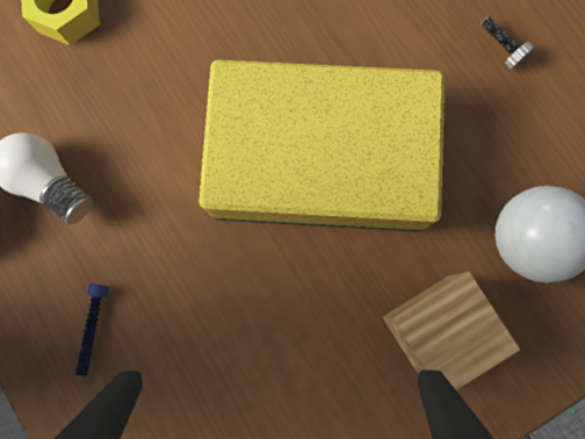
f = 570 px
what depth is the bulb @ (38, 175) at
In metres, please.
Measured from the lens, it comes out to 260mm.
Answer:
0.26
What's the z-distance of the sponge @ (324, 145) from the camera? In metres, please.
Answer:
0.246
